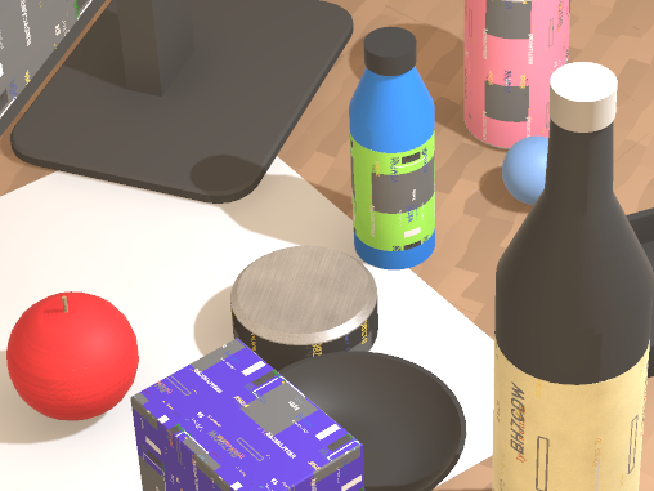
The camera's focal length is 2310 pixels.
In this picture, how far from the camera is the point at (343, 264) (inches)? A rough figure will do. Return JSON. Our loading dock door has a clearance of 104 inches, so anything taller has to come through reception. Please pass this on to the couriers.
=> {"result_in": 53}
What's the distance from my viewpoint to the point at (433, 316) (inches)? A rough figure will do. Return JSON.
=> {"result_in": 54}
